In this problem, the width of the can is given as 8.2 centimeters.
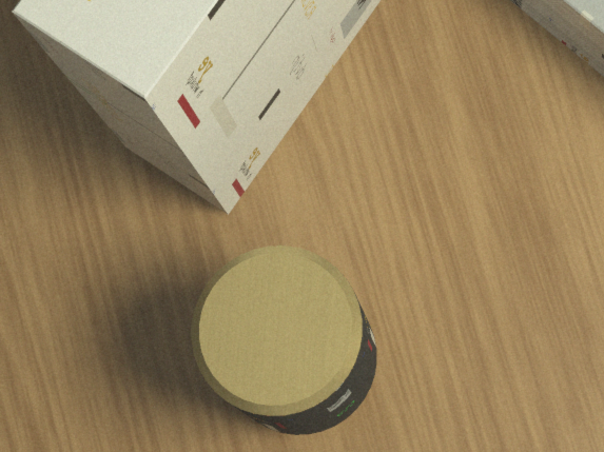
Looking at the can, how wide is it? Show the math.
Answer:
Actual span: about 8.2 cm (your figure)
So the width is 8.2 cm.
